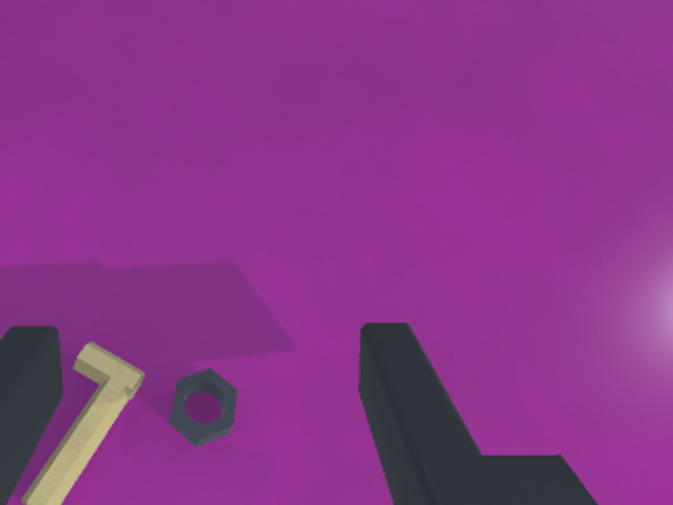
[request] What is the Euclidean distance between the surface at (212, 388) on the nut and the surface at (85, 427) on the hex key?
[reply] 3.4 centimeters
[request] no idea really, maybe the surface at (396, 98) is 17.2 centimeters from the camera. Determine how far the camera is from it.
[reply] 25.3 centimeters
